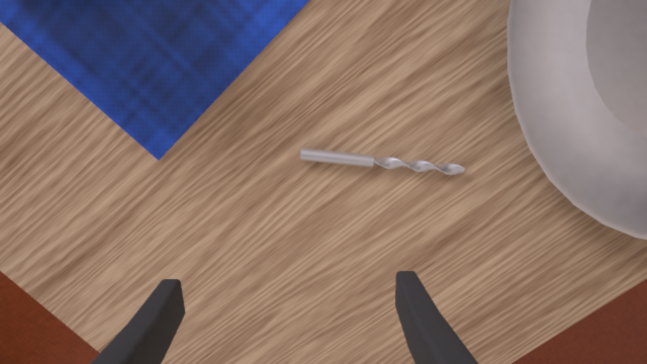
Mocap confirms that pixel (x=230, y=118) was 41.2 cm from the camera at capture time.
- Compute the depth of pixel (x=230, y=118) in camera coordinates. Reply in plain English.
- That's given as 41.2 cm.
